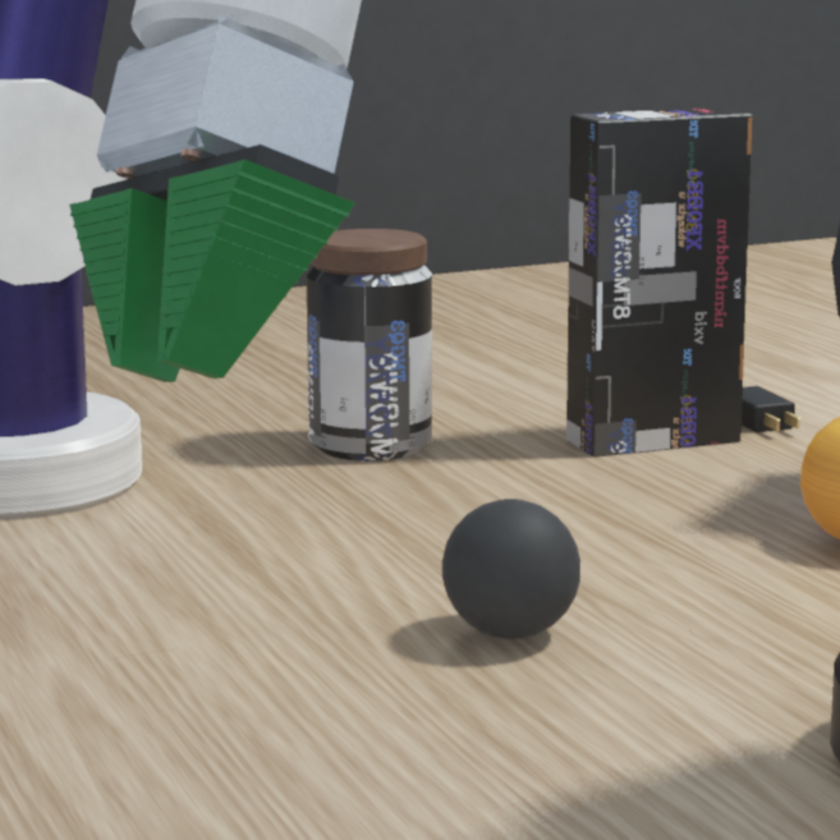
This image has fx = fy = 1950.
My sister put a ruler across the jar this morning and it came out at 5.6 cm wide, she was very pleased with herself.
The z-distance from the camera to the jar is 86.6 cm.
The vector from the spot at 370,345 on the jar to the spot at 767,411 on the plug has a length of 19.8 cm.
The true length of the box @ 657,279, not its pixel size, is 15.5 cm.
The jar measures 5.6 cm across.
